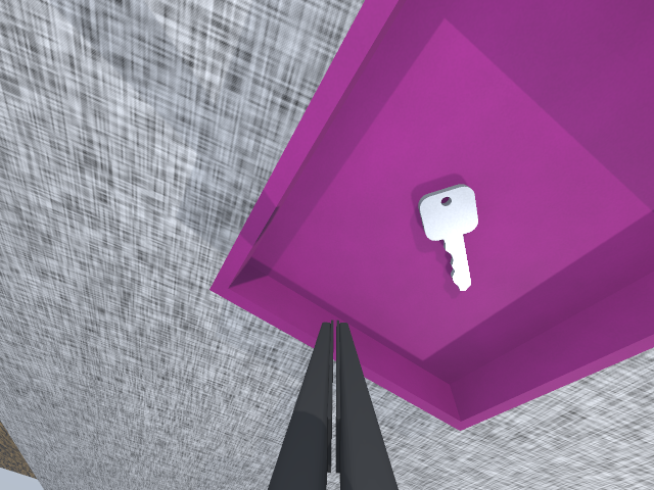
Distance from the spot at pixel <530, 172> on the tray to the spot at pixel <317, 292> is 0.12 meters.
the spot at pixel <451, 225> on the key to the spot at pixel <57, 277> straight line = 0.27 meters.
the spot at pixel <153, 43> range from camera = 0.1 meters.
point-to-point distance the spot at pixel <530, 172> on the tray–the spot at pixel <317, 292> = 0.12 meters.
